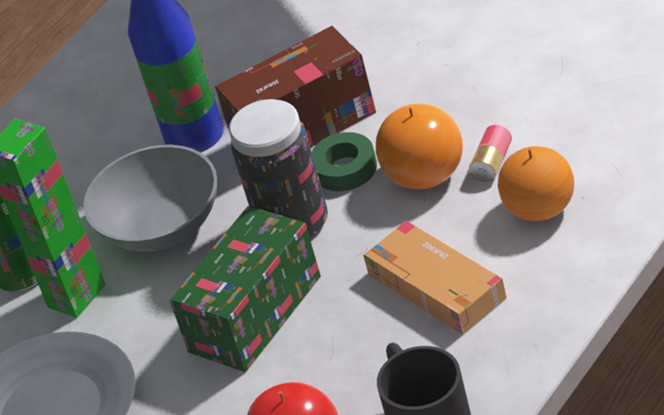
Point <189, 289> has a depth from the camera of 197 cm.
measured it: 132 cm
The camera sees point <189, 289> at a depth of 132 cm.
